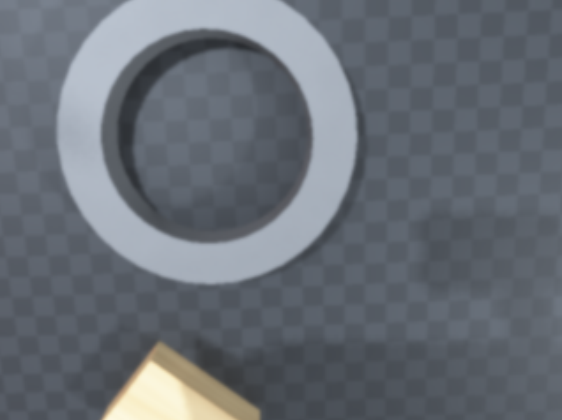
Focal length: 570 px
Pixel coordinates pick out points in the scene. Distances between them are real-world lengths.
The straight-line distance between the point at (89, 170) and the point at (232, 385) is 0.11 metres.
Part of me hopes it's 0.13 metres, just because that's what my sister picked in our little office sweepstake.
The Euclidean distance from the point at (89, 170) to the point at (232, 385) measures 0.11 metres.
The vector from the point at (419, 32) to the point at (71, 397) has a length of 0.21 metres.
